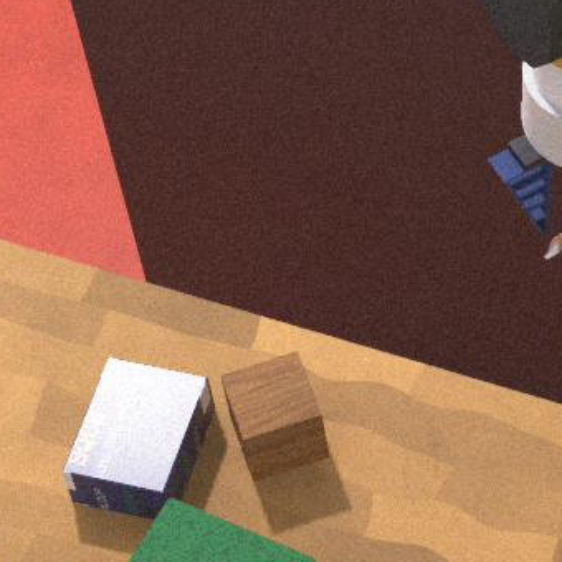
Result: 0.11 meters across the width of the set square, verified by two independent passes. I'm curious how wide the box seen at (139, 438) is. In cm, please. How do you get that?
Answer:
Distance ~ 147.1 cm
Endpoints: (85, 418), (195, 460)
Size in pixels = sqrt((195 - 85)**2 + (460 - 418)**2) = 118 px
Focal length ~ 2480 px
Real size = distance * size in pixels / focal length = 147.1 * 118 / 2480 = 7.0 cm
